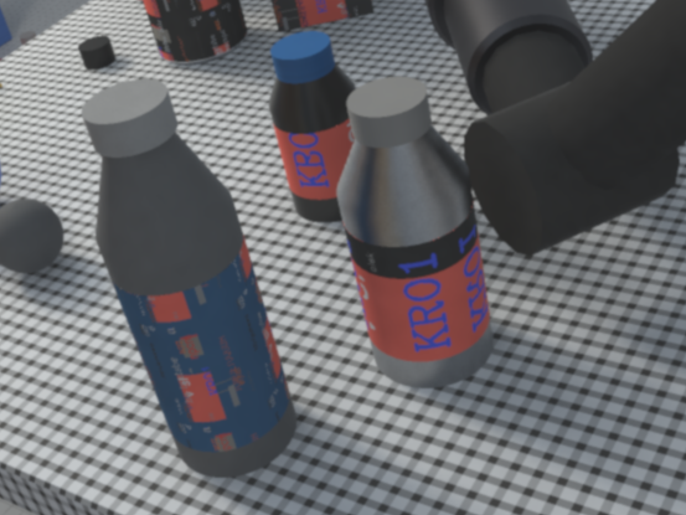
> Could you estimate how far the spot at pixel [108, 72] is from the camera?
76.4 cm
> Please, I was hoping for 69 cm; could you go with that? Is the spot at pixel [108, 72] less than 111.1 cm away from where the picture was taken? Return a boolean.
true
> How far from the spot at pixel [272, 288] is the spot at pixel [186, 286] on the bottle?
15.2 cm
